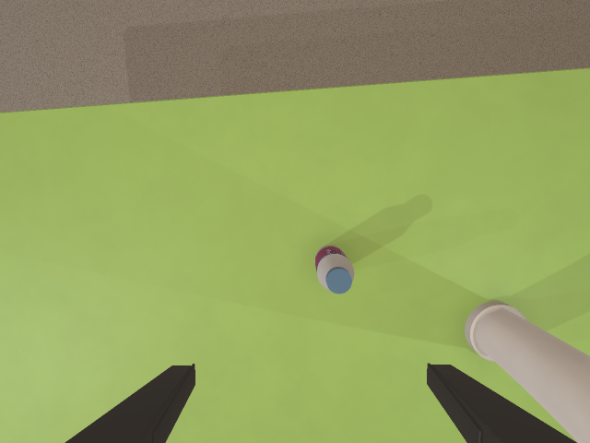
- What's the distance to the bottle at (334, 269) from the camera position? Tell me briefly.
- 40.3 centimeters from the camera.
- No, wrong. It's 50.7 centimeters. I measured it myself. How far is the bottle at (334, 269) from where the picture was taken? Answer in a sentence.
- That's 50.7 centimeters.
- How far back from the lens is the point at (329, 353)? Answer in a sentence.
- The camera is 69.2 centimeters from the point at (329, 353).
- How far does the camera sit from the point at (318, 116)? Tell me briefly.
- 65.8 centimeters.
